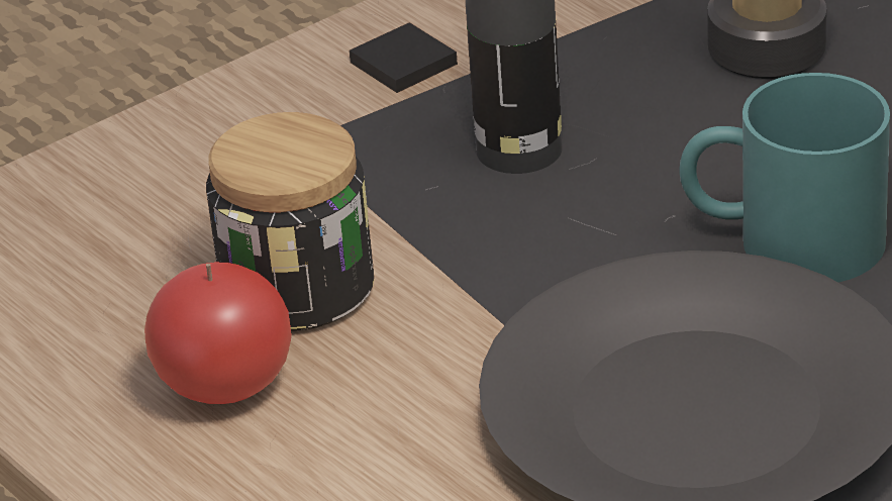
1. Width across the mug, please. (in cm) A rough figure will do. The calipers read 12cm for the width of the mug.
12
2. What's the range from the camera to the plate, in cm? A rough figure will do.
160
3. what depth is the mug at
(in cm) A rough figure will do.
163
